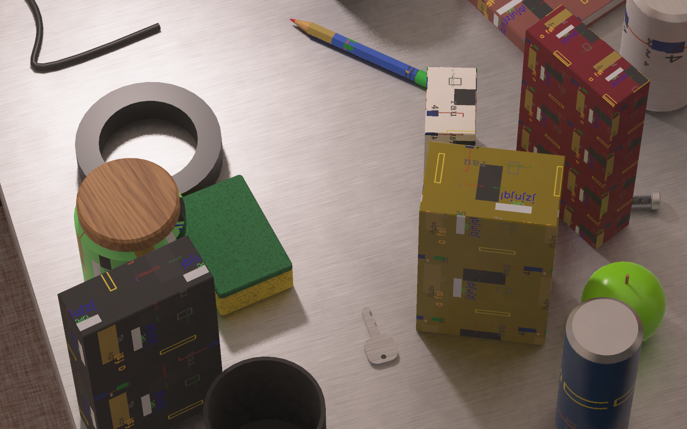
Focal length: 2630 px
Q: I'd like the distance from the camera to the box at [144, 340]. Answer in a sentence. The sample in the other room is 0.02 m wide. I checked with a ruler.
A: The scene depth at the box at [144, 340] is 1.79 m.
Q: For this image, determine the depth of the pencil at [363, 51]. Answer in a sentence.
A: The scene depth at the pencil at [363, 51] is 2.08 m.
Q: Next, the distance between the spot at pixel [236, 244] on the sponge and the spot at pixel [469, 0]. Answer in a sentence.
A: The straight-line distance between the spot at pixel [236, 244] on the sponge and the spot at pixel [469, 0] is 0.31 m.
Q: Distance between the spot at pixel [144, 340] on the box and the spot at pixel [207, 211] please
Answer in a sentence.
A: As the crow flies, the spot at pixel [144, 340] on the box to the spot at pixel [207, 211] is 0.2 m.
